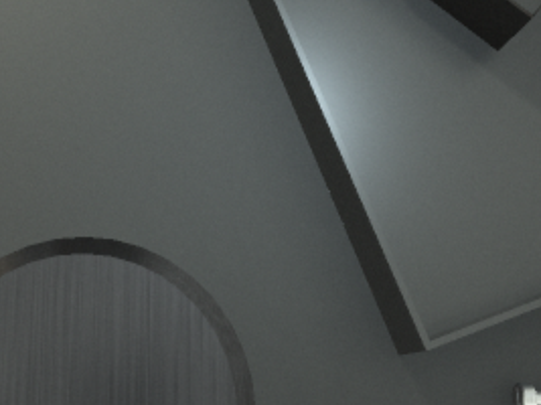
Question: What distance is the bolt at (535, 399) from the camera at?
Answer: Around 0.287 metres

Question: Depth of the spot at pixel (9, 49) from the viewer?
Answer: Around 0.294 metres

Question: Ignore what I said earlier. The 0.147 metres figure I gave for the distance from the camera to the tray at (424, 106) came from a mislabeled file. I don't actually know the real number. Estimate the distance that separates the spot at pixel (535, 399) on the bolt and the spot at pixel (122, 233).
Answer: Around 0.141 metres

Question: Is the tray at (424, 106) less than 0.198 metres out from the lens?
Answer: No

